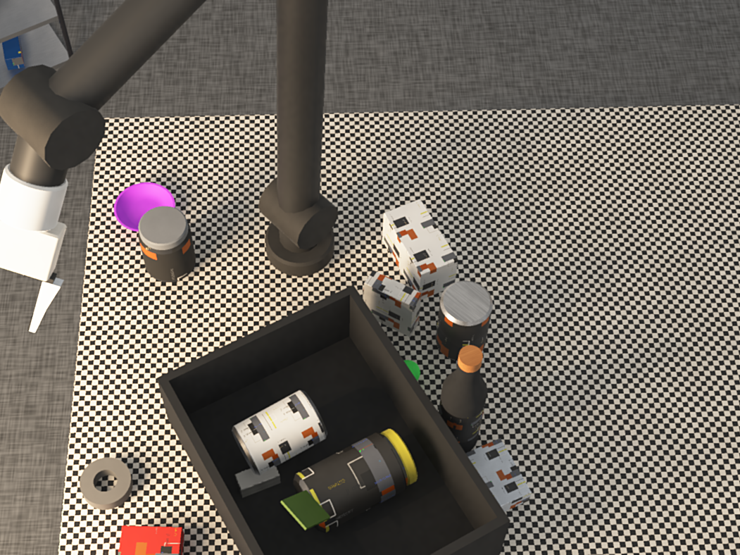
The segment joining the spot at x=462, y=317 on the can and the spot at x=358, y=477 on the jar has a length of 0.9 ft.
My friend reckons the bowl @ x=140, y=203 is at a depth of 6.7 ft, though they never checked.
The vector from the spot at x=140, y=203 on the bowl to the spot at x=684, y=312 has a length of 2.8 ft.
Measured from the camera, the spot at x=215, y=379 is 5.6 ft away.
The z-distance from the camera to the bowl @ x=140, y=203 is 6.4 ft.
